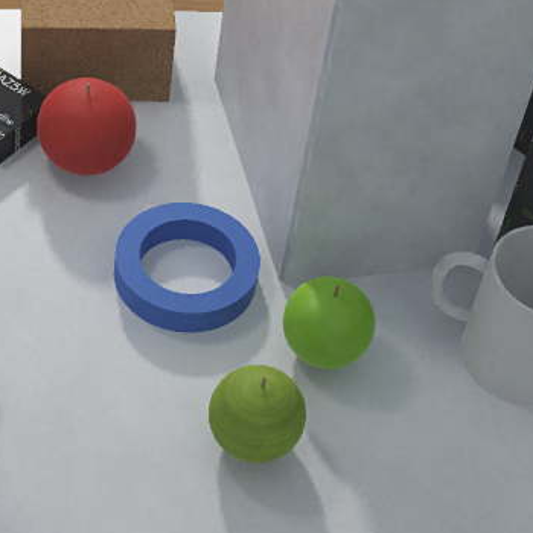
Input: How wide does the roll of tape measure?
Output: approx. 4.4 in
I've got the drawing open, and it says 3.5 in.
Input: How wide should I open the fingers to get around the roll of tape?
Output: 3.5 in
